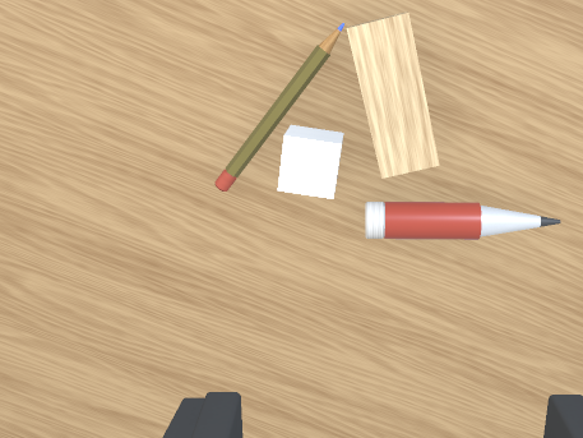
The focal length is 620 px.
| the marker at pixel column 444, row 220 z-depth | 30 cm |
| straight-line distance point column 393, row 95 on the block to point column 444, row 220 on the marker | 6.7 cm |
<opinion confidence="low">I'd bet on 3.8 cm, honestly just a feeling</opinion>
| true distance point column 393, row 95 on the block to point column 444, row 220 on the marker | 6.7 cm |
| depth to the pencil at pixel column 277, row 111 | 30.4 cm |
